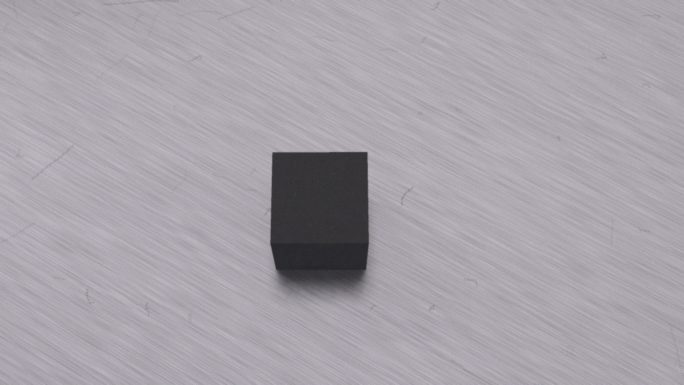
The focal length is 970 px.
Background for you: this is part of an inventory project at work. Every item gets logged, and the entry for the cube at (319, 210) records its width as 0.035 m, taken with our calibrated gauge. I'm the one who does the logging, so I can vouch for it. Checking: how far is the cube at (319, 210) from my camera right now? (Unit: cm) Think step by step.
Actual size = 3.5 cm (your figure)
Opposite edges: (271, 211), (368, 211)
Size in the image = 368 - 271 = 97 px
Distance = focal length × actual size / size in the image = 970 × 3.5 / 97 = 35.0 cm
